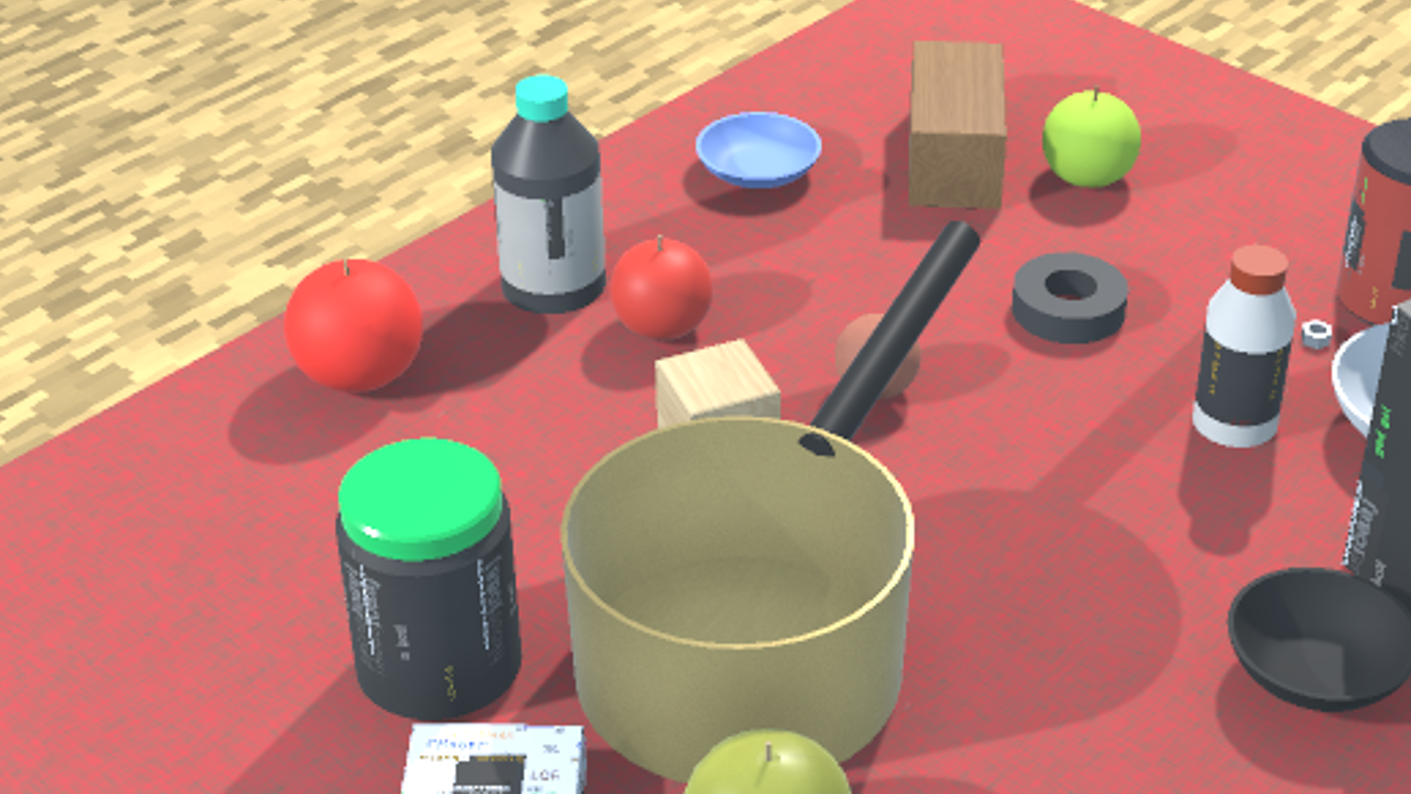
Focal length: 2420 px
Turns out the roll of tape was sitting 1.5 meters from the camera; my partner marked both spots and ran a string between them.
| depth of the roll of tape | 1.5 meters |
